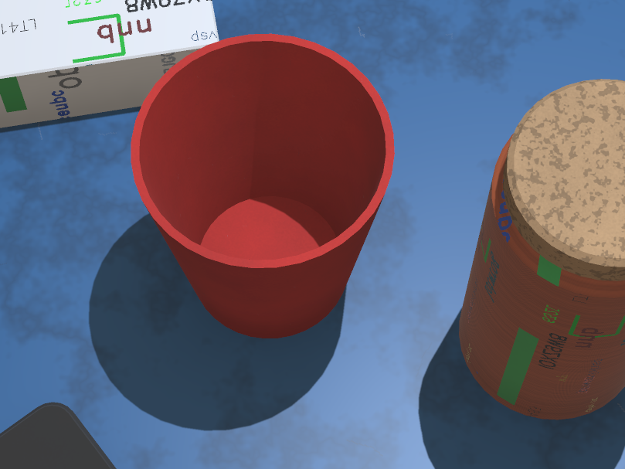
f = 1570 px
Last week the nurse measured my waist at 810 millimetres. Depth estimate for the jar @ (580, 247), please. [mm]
Seen from the camera, the jar @ (580, 247) lies at a depth of 480 millimetres.
